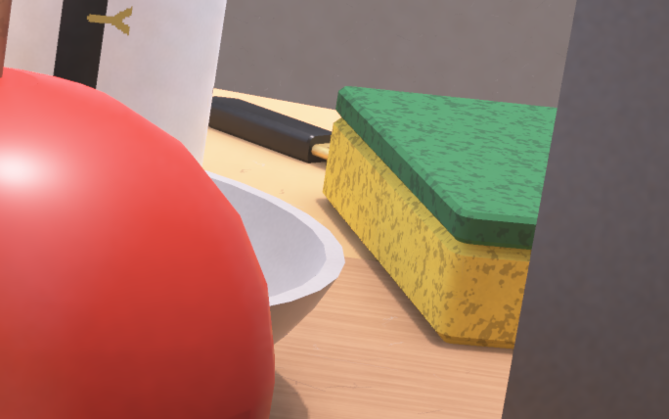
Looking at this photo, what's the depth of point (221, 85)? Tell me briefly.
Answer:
The distance from the camera to point (221, 85) is 286.8 centimetres.
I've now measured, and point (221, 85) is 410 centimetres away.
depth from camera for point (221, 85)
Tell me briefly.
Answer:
The scene depth at point (221, 85) is 410 centimetres.
